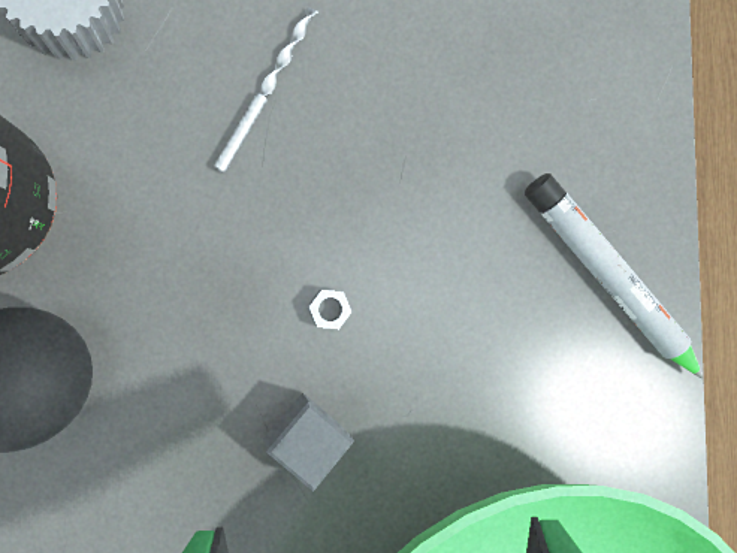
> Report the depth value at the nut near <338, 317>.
200mm
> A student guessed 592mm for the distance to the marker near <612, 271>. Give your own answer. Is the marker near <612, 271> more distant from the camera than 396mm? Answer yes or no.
No
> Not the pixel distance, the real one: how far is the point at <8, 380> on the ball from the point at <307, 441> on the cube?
83mm
